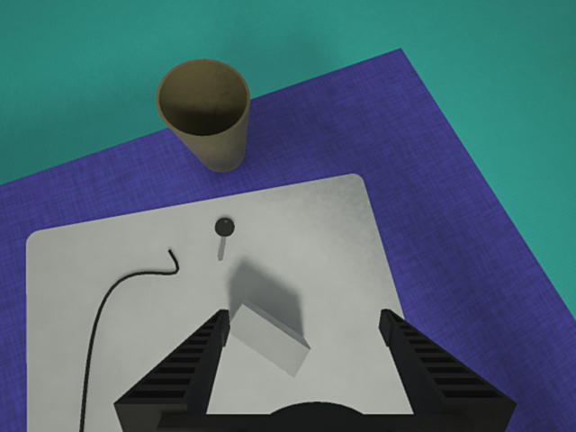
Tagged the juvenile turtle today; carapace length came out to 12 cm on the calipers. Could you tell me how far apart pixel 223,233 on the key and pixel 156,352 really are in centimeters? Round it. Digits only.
15

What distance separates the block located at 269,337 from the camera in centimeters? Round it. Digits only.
26

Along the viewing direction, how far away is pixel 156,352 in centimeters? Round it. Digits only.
29

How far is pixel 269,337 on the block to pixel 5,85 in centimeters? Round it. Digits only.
171

